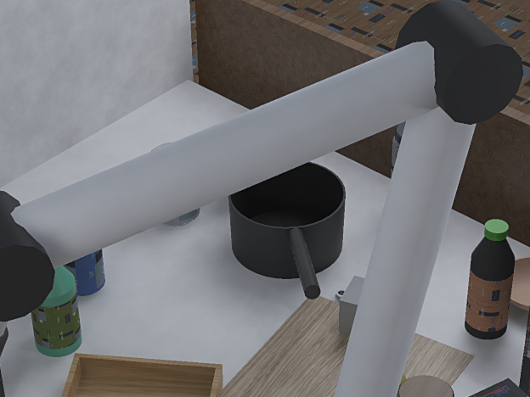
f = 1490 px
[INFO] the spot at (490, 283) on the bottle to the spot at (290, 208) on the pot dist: 40 cm
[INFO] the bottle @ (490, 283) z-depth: 197 cm
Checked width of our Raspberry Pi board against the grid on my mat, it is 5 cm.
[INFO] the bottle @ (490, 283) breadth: 6 cm
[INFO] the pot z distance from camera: 228 cm
